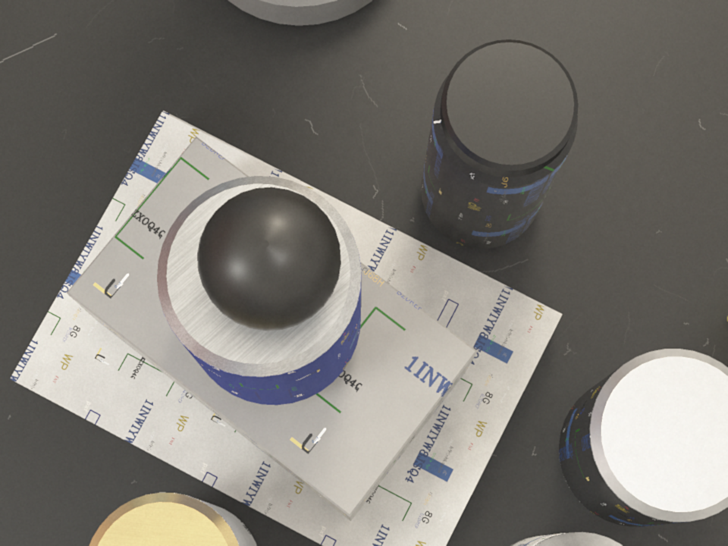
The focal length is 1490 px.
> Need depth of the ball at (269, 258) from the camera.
48.5 cm
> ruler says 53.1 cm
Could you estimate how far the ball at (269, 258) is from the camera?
53.1 cm
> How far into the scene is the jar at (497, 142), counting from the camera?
66.9 cm
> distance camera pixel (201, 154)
71.8 cm
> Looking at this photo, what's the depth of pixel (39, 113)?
84.5 cm
